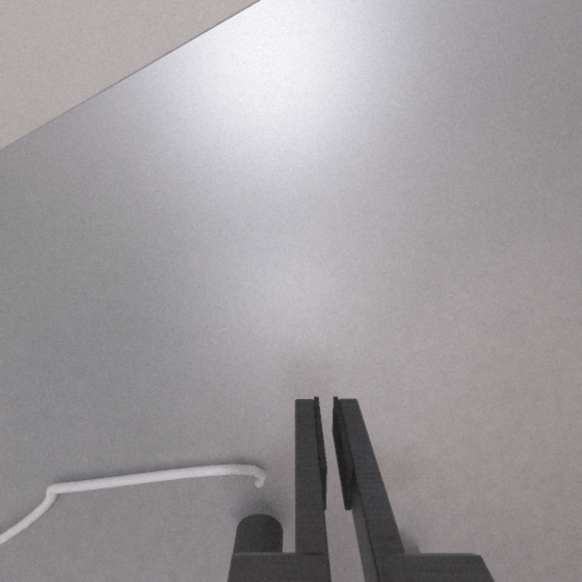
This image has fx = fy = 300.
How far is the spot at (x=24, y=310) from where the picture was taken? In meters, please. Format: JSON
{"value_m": 0.187}

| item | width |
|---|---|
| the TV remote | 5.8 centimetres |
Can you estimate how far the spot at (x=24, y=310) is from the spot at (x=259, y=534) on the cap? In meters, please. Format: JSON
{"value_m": 0.219}

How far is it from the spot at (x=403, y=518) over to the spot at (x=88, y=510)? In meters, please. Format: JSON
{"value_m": 0.242}

